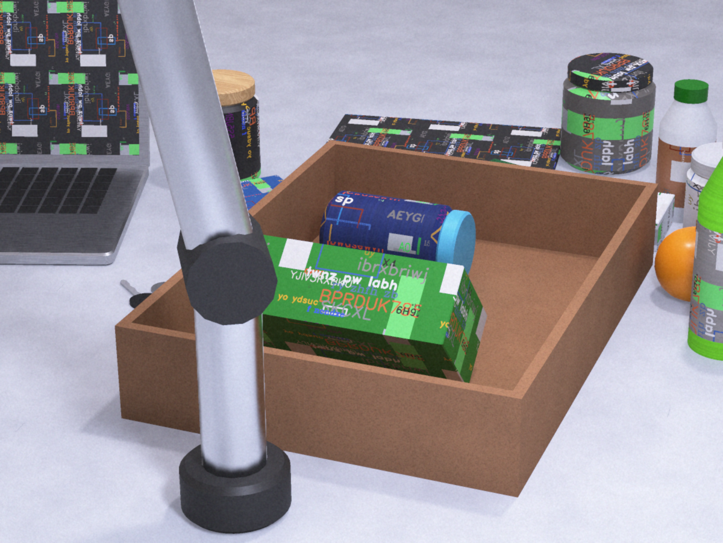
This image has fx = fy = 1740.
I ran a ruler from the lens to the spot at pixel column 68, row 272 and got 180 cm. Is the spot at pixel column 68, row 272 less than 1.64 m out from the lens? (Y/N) N.
